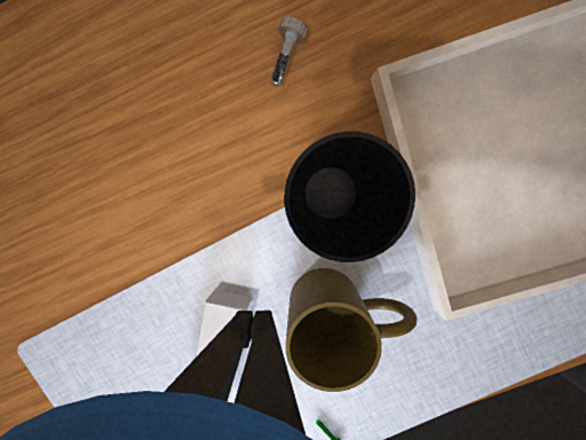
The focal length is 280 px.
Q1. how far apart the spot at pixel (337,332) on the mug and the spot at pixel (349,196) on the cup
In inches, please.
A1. It comes to 5 inches.

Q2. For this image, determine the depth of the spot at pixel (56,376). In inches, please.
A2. I'd say 11 inches.

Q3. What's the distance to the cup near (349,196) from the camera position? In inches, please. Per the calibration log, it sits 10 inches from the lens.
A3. Depth: 10 inches.

